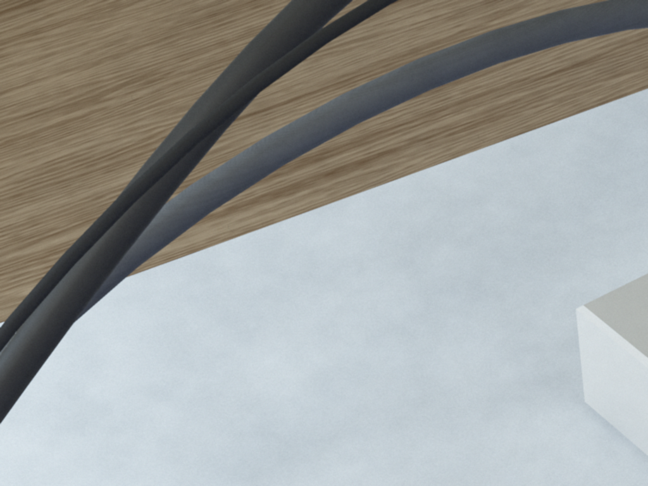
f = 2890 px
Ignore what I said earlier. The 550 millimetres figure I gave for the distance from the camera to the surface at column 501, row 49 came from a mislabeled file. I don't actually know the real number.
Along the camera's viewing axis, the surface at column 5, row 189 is 2437 millimetres out.
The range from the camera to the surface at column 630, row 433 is 1046 millimetres.
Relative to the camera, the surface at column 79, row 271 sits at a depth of 807 millimetres.
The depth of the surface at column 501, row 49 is 866 millimetres.
